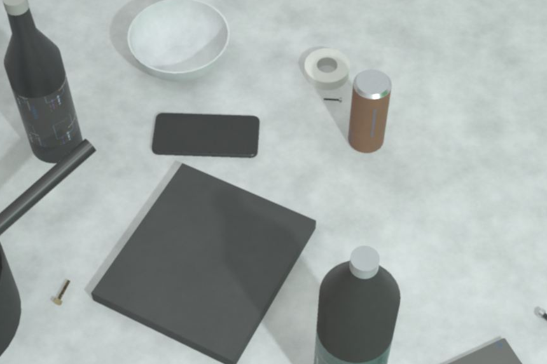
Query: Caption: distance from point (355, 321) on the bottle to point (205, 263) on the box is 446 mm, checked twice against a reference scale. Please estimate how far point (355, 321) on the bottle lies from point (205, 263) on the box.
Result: Based on your figure, 446 mm.
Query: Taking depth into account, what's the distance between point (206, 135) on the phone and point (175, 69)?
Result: Straight line: 185 mm.
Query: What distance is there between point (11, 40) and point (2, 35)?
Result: I get 429 mm.
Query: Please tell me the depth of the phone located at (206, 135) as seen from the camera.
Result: The camera is 1936 mm from the phone located at (206, 135).
